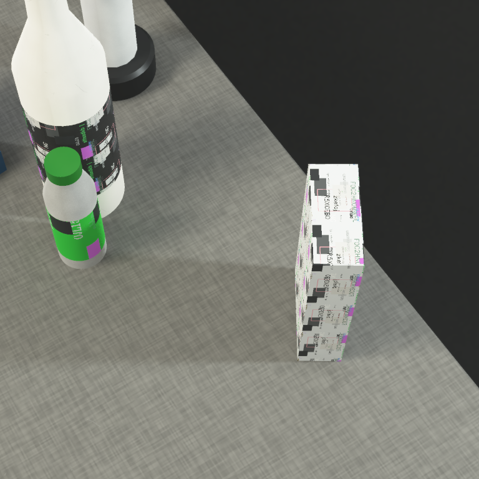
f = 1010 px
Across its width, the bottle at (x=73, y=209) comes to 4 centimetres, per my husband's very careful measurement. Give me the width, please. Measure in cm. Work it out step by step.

True size = 4.0 cm (as stated)
No estimate is needed, so the answer is 4.0 cm.
